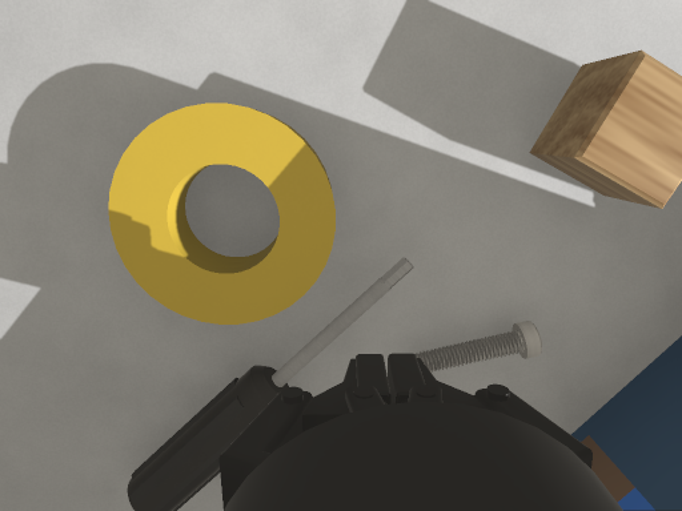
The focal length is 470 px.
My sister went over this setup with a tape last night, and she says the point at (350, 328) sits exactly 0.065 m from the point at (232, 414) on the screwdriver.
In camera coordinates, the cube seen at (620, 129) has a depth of 0.166 m.
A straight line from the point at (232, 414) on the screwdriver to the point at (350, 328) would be 0.065 m long.
